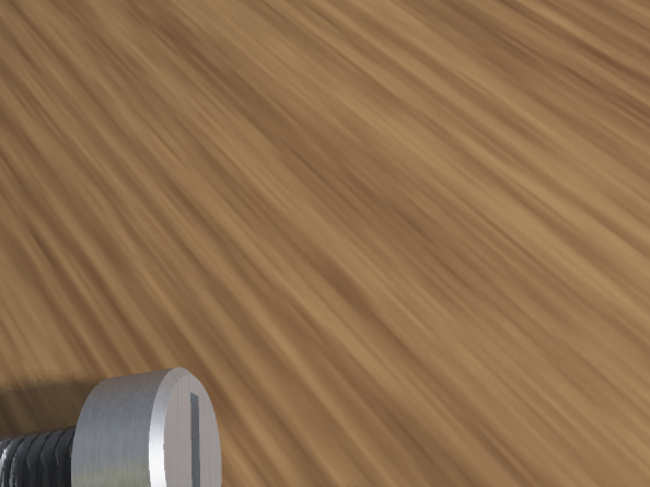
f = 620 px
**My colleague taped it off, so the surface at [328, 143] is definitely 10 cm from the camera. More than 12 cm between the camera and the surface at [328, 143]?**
nope

